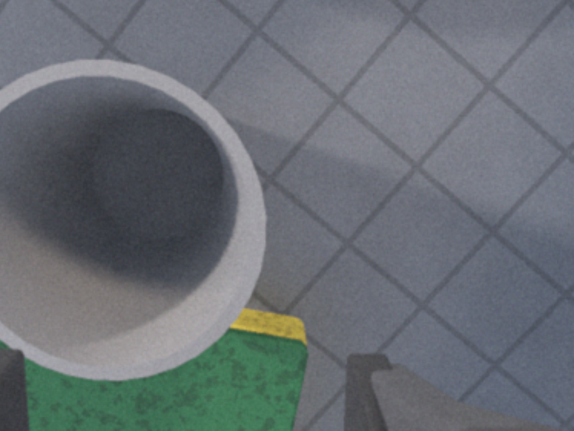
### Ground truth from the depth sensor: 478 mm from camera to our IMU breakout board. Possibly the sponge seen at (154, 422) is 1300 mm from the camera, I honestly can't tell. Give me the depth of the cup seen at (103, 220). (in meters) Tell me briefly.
The cup seen at (103, 220) is at a depth of 0.2 m.

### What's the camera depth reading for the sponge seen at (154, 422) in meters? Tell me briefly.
Measured from the camera, the sponge seen at (154, 422) is 0.198 m away.

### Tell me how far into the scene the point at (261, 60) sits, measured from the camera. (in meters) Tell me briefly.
Along the camera's viewing axis, the point at (261, 60) is 0.201 m out.

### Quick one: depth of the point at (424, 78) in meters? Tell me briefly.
The distance from the camera to the point at (424, 78) is 0.204 m.

